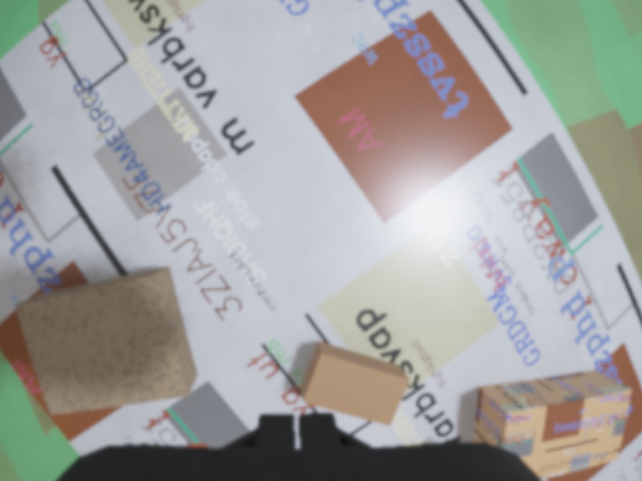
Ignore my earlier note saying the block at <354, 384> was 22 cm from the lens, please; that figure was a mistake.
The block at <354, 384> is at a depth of 26 cm.
